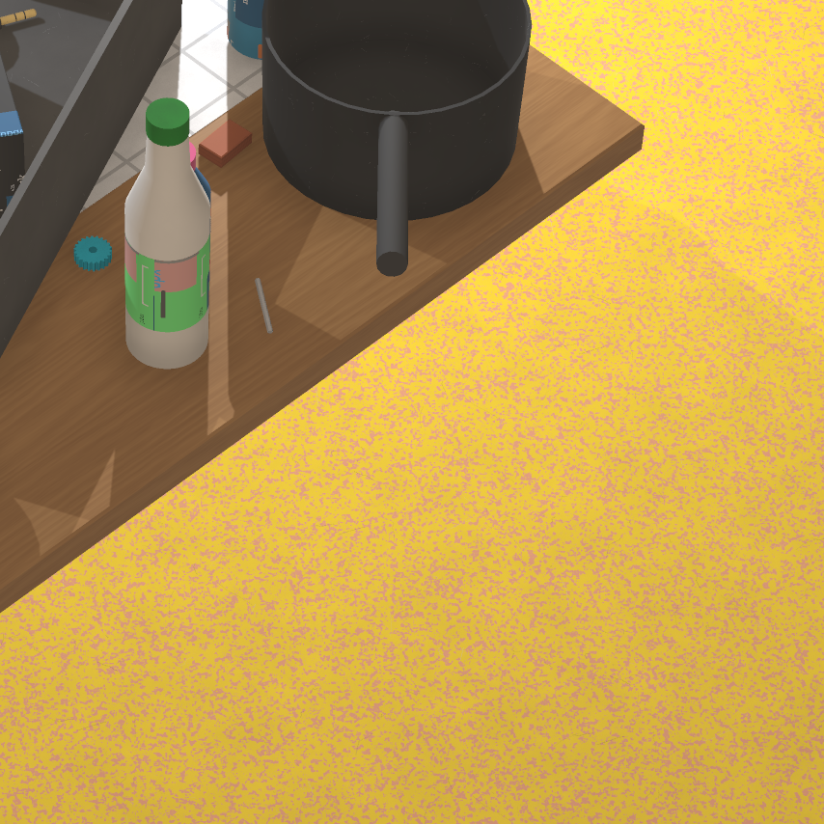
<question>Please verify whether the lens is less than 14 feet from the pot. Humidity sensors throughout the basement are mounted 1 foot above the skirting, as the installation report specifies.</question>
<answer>Yep.</answer>
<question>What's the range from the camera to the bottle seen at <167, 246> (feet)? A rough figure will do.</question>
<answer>9 feet.</answer>
